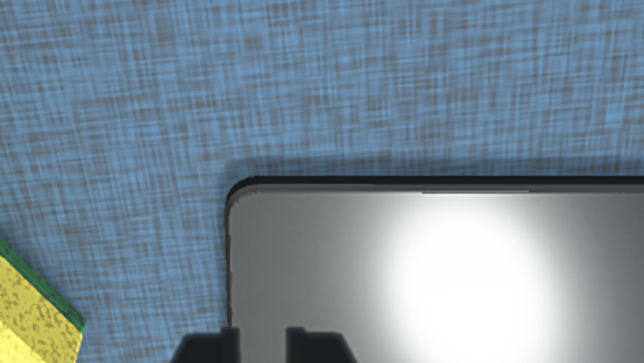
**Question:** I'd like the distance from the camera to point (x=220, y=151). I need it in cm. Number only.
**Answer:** 25

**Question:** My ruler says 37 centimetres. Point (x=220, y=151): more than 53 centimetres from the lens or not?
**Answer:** No

